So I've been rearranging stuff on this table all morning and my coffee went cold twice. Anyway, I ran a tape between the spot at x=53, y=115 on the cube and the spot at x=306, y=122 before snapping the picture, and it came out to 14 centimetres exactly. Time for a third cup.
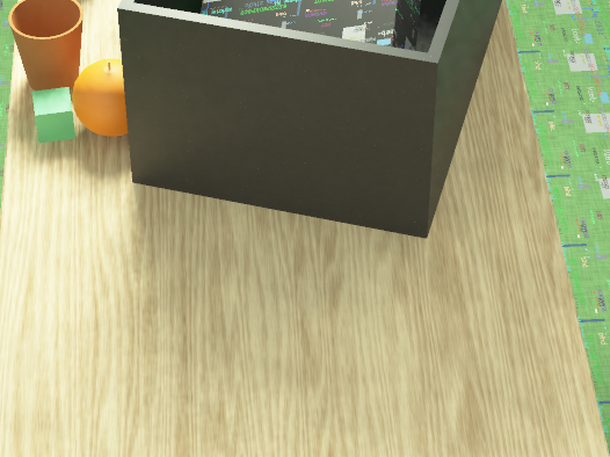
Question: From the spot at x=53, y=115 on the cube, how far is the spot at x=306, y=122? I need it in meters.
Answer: 0.14 meters

